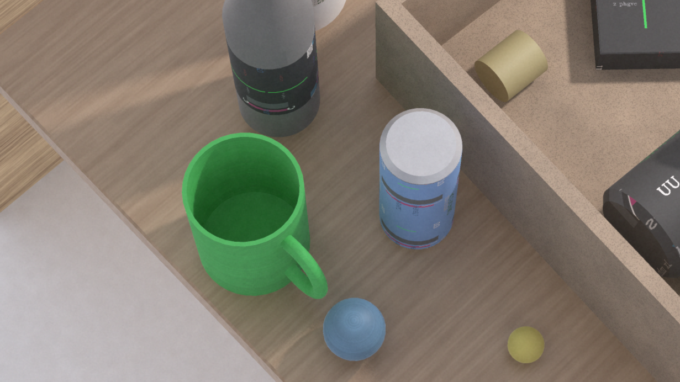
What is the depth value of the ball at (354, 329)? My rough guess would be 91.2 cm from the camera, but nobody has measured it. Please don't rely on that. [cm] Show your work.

Actual size: about 4.2 cm
Edge pixels: (323, 329), (385, 329)
Apparent size = 385 - 323 = 62 px
Focal length: about 1650 px
Distance from the camera = focal length * actual size / apparent size = 1650 * 4.2 / 62 = 111.8 cm
